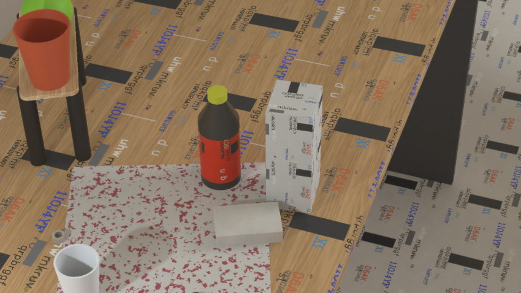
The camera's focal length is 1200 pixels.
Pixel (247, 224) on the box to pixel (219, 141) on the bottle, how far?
0.13 m
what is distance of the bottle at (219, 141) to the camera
1.82 m
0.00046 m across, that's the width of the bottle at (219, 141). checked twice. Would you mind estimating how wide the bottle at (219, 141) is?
It looks closer to 0.06 m, so I'd double-check that 0.00046 m.
